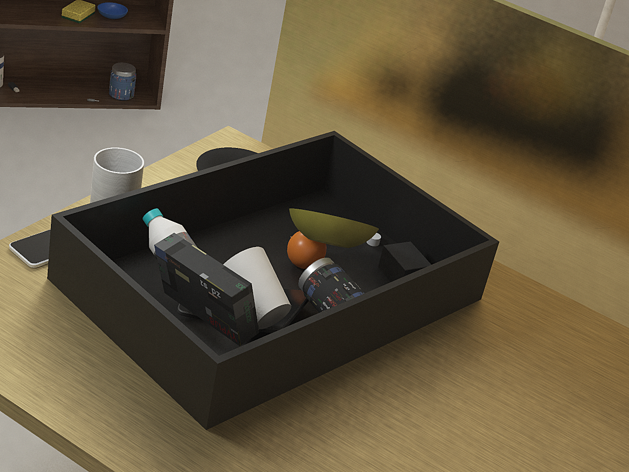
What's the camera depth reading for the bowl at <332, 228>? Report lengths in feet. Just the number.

6.2

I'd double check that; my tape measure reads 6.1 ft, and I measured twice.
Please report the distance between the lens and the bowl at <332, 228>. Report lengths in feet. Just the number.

6.1

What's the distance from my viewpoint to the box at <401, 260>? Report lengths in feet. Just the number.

6.5

